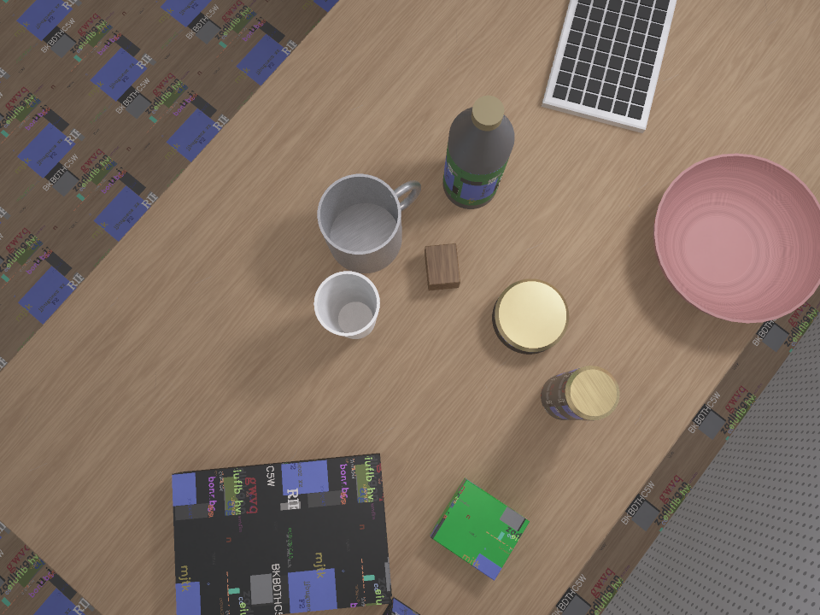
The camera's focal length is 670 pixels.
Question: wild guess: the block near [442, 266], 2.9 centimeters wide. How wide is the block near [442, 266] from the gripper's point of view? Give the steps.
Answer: Depth ≈ 77.3 cm
Opposite edges: (426, 268), (458, 265)
Apparent size = √((458 - 426)² + (268 - 265)²) = 32 px
Physical size = depth × apparent size / focal length = 77.3 × 32 / 670 = 3.7 cm
